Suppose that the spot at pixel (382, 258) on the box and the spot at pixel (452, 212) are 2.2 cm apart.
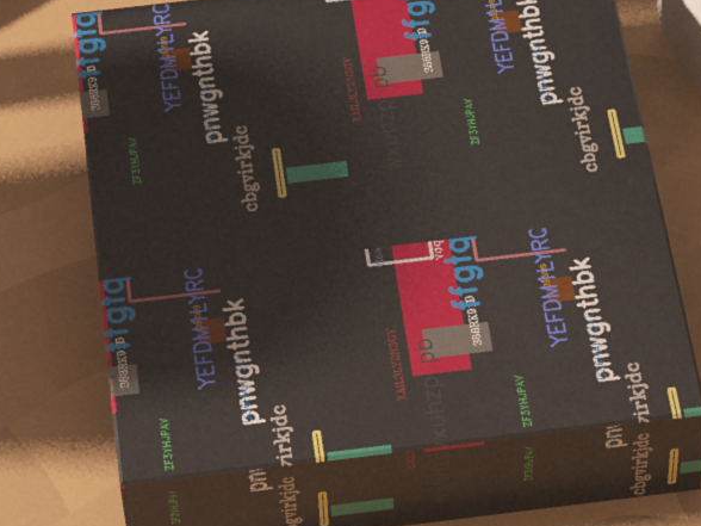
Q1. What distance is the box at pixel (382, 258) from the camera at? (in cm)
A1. 87 cm

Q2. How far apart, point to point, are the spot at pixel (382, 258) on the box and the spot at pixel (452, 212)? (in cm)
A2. 2.2 cm

